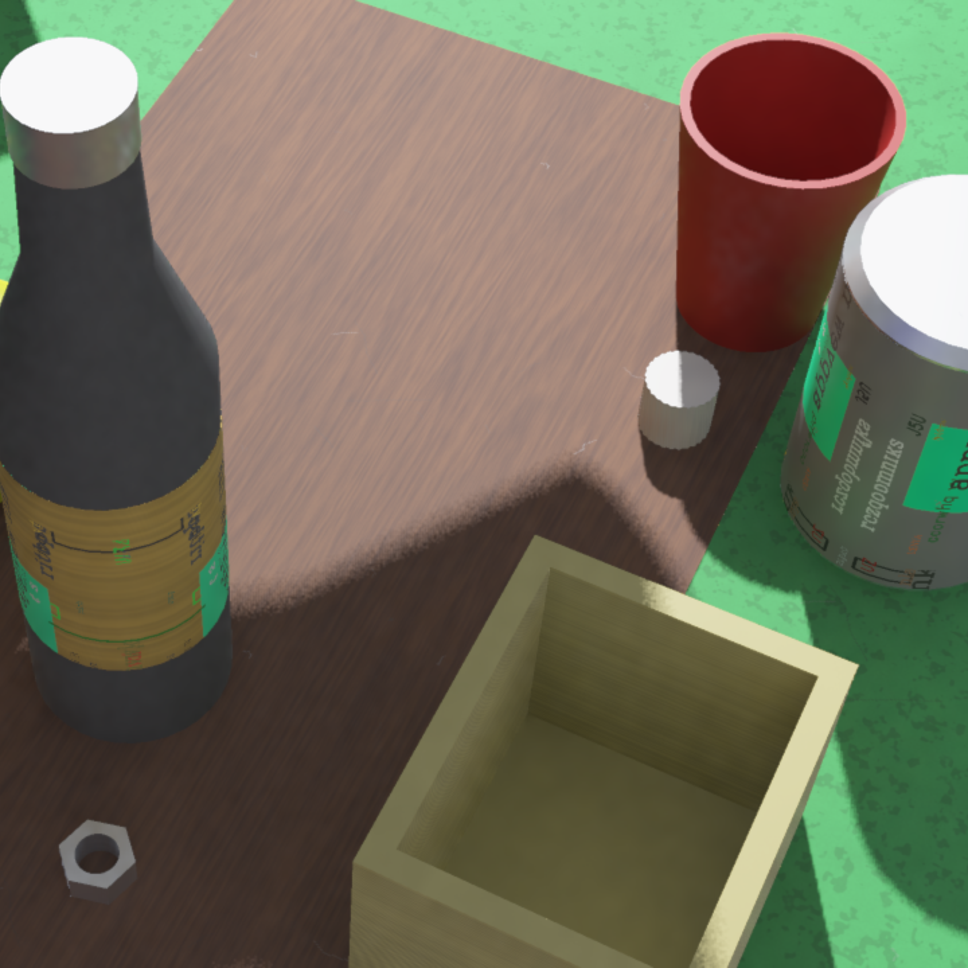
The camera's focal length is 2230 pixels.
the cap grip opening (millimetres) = 22
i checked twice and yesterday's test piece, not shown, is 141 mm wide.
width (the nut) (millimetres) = 19
